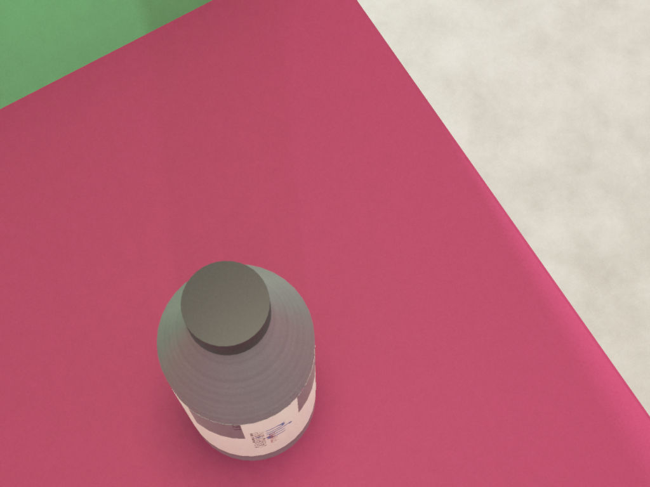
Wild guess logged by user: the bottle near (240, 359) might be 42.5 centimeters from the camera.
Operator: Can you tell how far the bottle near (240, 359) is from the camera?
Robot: 38.5 centimeters
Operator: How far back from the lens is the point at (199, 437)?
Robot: 51.6 centimeters
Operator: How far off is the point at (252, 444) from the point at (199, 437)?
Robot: 5.5 centimeters
